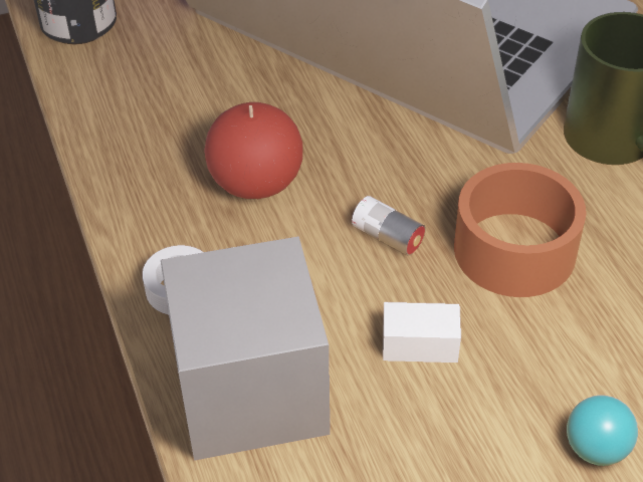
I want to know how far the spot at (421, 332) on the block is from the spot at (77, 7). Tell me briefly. Just about 45 cm.
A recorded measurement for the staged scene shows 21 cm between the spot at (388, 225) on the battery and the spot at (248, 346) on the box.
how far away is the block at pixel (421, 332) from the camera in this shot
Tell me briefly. 80 cm.
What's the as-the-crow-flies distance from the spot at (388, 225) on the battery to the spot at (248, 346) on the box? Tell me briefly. 21 cm
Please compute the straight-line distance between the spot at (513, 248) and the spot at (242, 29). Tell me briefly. It comes to 37 cm.
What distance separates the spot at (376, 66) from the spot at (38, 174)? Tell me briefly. I get 115 cm.
